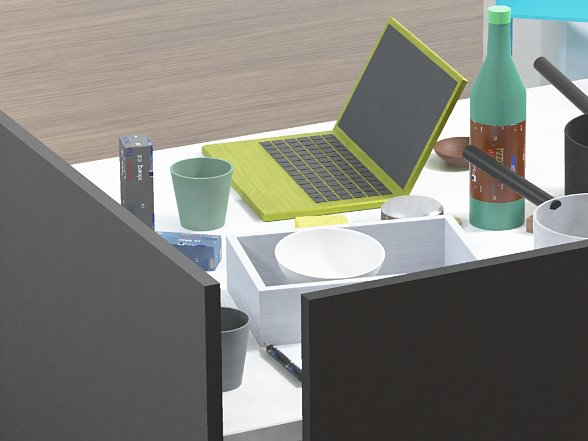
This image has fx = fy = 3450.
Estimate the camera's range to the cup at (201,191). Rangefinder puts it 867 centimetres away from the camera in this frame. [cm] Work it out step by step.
Depth = 867.0 cm (given)
Answer: 867.0 cm
